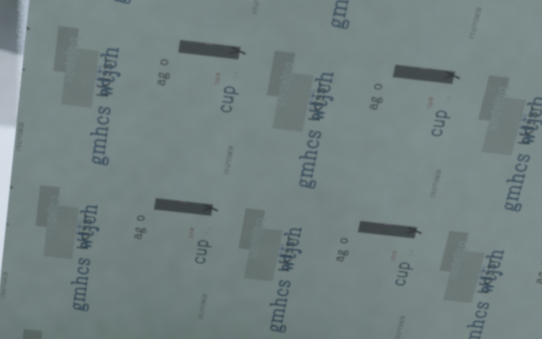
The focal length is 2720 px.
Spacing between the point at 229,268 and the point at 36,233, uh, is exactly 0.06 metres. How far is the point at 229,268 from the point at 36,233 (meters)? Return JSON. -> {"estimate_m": 0.06}
